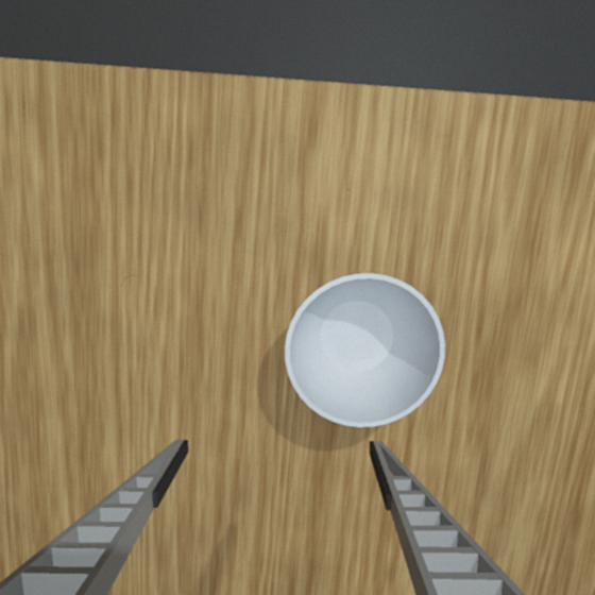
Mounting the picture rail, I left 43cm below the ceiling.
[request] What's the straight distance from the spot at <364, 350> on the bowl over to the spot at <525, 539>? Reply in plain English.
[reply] Close to 20.5cm.
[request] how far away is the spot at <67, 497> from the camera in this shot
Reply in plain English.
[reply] The camera is 30.8cm from the spot at <67, 497>.
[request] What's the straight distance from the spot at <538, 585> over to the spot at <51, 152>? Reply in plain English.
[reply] I'd say 49.5cm.
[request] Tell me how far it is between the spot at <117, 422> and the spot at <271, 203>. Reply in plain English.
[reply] Straight line: 20.2cm.
